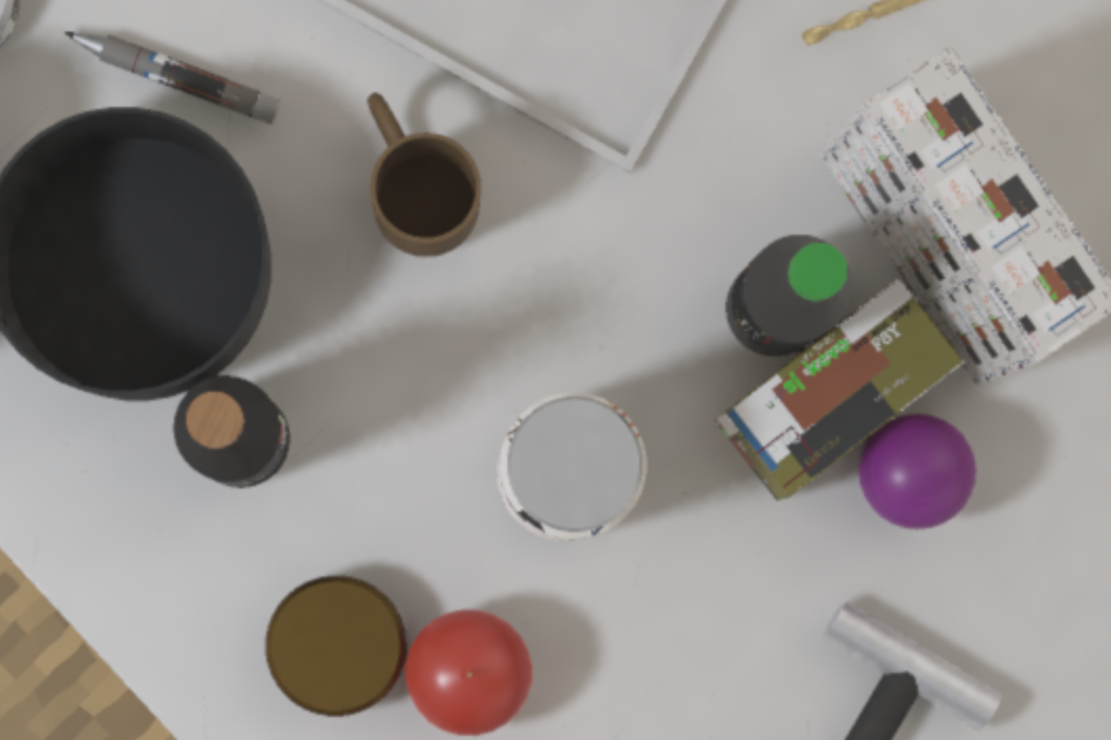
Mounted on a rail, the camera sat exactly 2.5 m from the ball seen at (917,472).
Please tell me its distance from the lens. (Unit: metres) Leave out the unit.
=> 2.5
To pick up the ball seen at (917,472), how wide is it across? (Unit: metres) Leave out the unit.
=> 0.09
